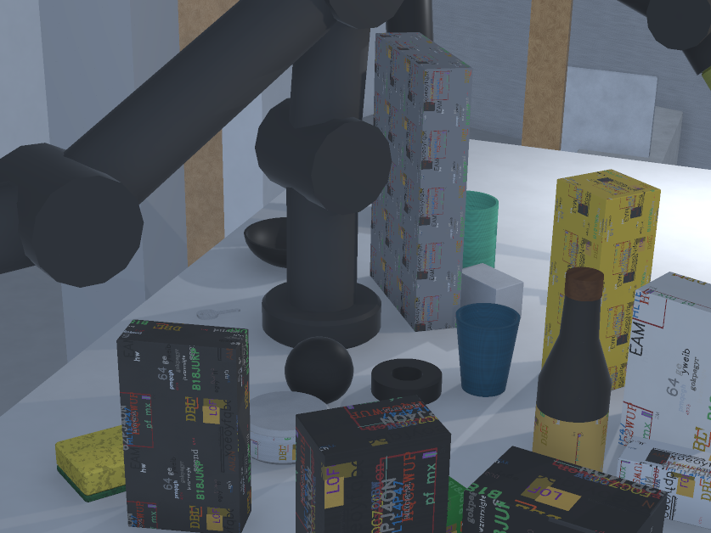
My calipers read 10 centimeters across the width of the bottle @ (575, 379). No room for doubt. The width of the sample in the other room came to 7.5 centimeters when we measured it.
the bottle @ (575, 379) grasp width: 10 centimeters
